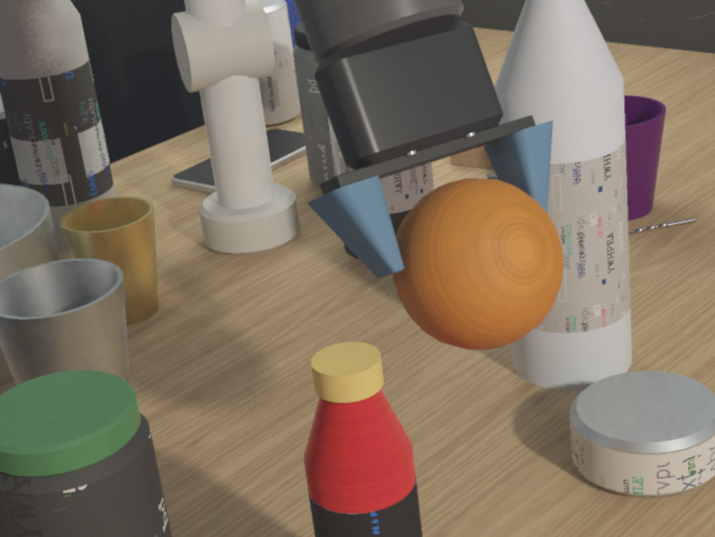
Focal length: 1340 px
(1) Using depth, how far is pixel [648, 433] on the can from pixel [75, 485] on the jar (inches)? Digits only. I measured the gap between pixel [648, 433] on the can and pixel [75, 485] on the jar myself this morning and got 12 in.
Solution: 12
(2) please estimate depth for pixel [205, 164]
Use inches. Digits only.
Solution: 49.4
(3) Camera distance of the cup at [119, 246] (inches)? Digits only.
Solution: 37.1
